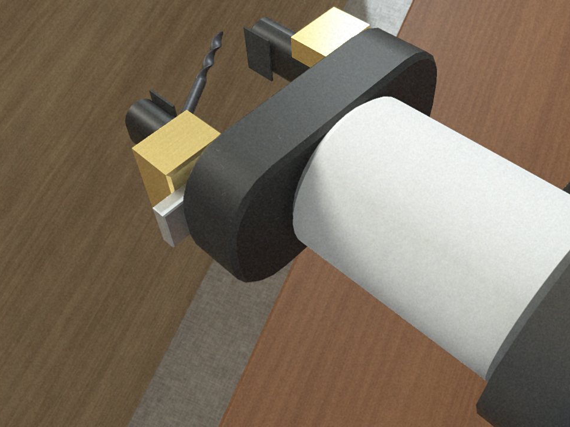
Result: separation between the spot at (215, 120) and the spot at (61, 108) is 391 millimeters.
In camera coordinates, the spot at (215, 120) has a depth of 865 millimeters.
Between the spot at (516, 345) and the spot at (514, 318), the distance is 8 millimeters.
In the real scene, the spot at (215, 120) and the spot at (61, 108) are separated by 391 millimeters, point to point.
